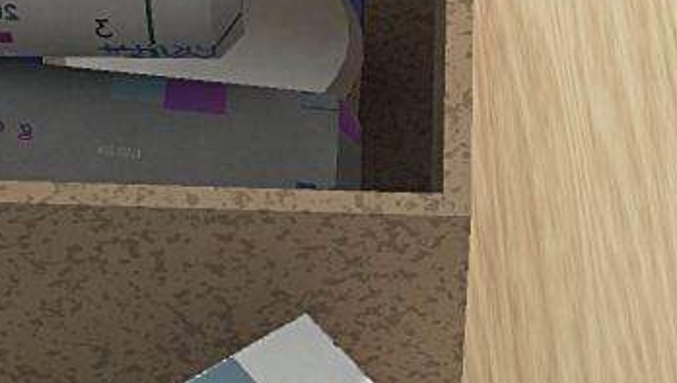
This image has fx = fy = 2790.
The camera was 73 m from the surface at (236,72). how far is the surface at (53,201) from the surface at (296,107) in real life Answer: Approx. 12.3 centimeters
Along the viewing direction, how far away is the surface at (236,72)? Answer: About 72.8 centimeters, going by the photo. Is 73 m a typo?
